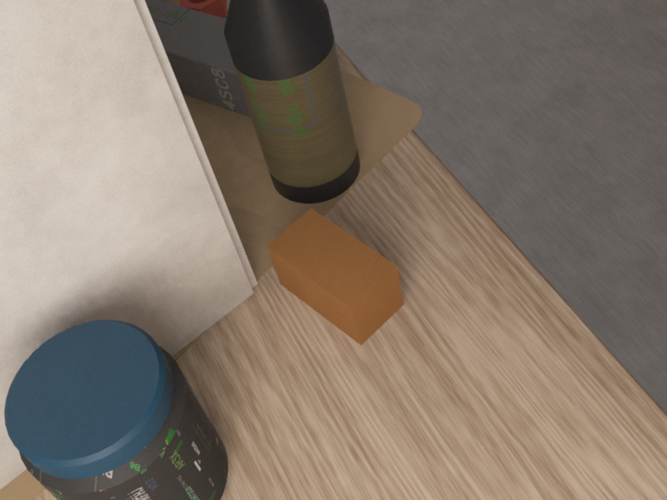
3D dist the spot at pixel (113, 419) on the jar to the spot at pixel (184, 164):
13 centimeters
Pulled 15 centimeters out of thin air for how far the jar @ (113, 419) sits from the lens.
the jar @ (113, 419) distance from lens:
35 centimeters
